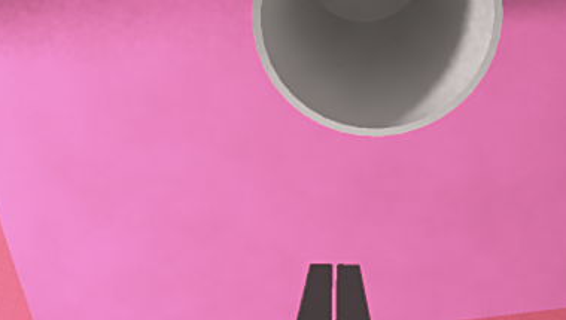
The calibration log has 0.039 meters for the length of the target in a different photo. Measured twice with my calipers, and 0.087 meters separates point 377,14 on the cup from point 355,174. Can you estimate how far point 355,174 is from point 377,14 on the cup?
0.087 meters

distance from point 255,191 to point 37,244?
0.122 meters

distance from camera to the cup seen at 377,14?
0.41 meters

